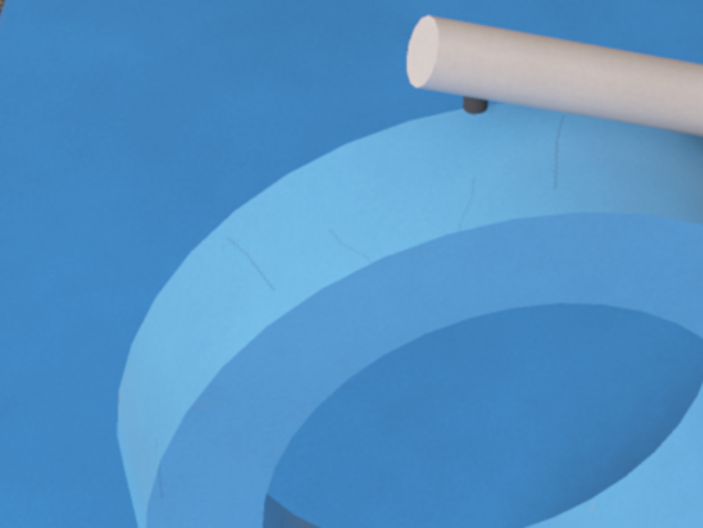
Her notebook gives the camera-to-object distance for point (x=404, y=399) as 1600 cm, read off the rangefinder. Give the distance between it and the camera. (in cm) 1600 cm can't be right. It looks like about 81.4 cm.
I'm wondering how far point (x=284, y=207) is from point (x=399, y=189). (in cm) 1.8 cm.
